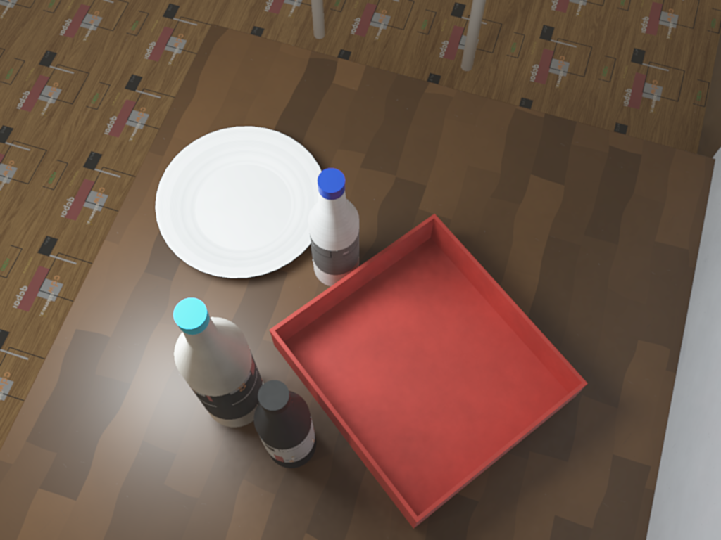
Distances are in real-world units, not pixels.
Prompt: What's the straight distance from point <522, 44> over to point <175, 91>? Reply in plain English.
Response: About 868 millimeters apart.

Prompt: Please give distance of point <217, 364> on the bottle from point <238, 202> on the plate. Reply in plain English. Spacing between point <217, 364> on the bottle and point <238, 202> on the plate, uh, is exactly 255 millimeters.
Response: Straight line: 255 millimeters.

